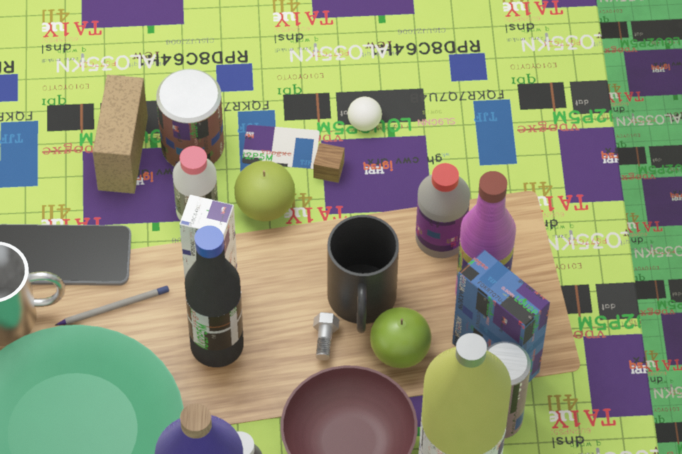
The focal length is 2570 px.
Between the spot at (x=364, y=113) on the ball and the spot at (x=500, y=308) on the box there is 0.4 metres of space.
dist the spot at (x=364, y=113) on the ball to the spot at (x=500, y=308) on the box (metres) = 0.4
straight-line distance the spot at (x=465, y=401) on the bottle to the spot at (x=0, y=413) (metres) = 0.6
